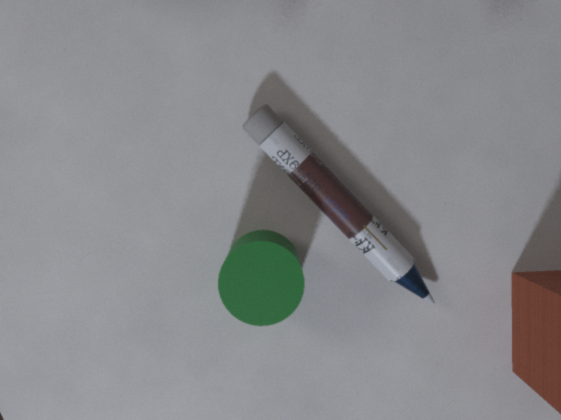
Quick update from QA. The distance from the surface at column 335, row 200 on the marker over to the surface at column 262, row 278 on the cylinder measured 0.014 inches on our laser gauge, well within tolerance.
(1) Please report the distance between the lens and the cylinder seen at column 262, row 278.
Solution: approximately 10 inches
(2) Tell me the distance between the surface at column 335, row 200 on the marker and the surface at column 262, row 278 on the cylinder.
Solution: That 0.014 inches doesn't fit this picture. I'd estimate 2 inches.
